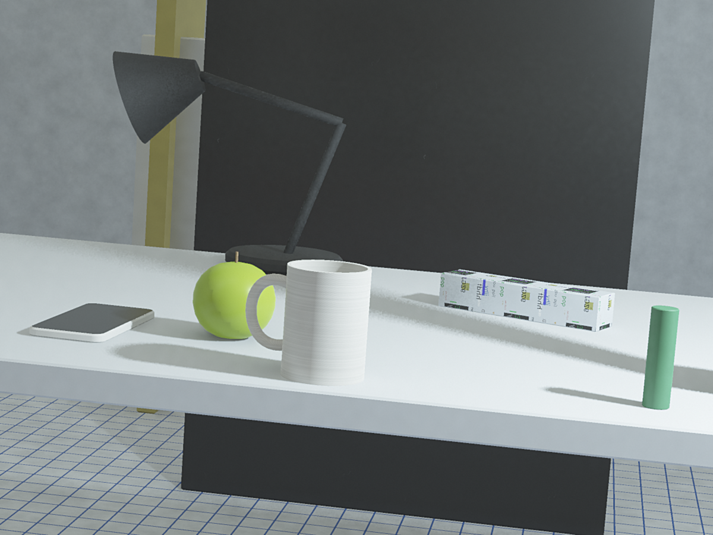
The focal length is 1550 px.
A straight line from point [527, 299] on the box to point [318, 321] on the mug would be 0.44 meters long.
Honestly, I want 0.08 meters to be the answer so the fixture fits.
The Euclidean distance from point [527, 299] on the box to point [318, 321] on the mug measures 0.44 meters.
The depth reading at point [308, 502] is 3.01 meters.
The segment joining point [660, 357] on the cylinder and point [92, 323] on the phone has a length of 0.52 meters.
